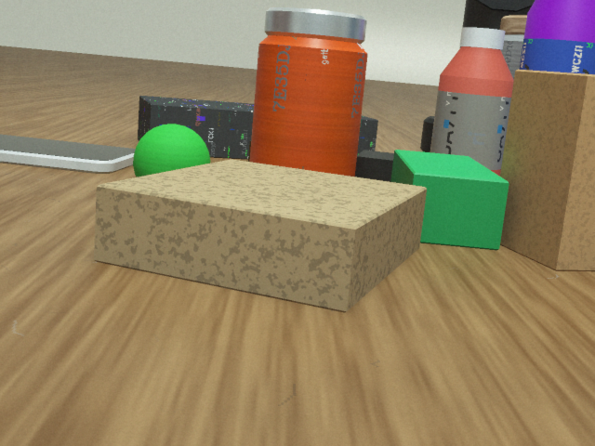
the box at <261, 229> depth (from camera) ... 0.256 m
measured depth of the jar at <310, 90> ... 0.419 m
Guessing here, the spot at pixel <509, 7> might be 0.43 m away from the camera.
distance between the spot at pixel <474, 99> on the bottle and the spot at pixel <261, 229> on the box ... 0.32 m
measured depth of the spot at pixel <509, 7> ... 0.69 m
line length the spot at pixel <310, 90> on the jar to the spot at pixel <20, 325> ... 0.243 m
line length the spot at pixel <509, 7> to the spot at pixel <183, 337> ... 0.567 m
